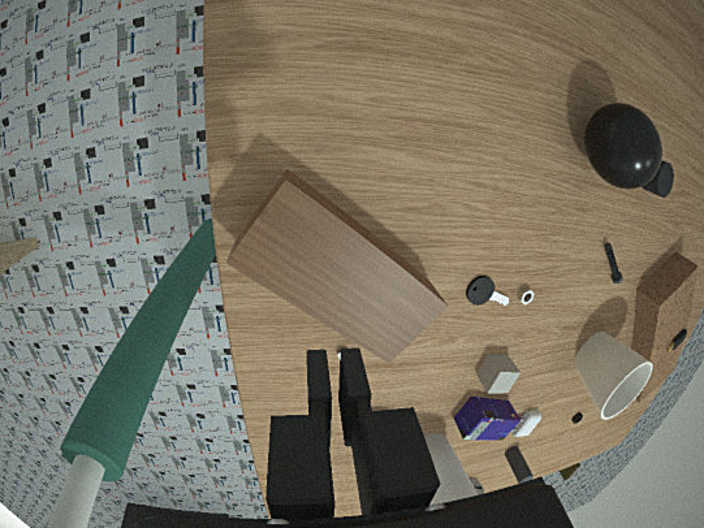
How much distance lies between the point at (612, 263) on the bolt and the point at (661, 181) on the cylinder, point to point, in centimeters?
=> 9.9cm
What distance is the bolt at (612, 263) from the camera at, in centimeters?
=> 27cm
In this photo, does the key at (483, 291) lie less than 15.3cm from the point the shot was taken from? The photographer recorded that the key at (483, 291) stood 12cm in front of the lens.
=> Yes
